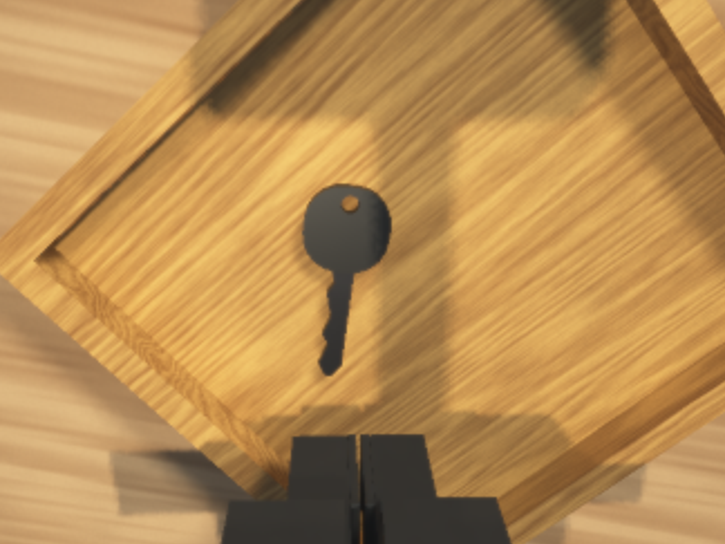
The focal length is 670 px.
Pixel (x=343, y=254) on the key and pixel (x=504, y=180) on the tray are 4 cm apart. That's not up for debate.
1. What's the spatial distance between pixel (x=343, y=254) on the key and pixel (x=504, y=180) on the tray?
4 cm
